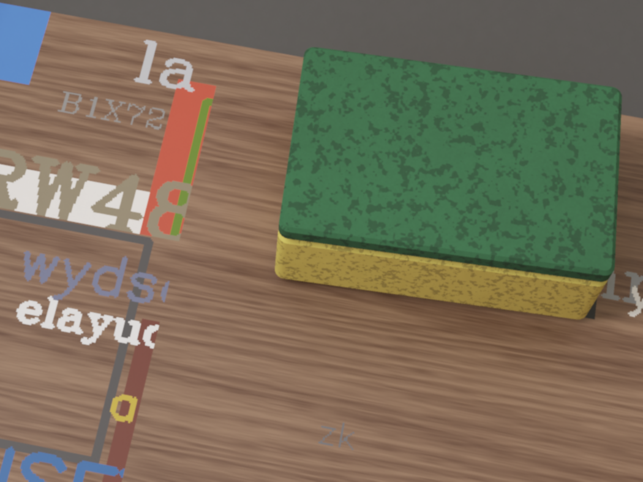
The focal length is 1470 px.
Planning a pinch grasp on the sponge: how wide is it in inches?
3.3in or so.
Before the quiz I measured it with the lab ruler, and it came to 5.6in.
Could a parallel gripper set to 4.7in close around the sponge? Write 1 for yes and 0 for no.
0
